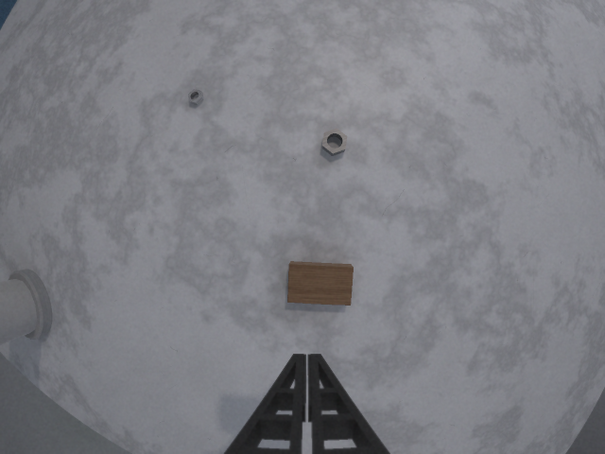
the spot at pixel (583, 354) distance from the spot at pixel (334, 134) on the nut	41.2 cm
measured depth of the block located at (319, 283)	22.8 cm
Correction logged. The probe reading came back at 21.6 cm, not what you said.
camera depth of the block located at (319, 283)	21.6 cm
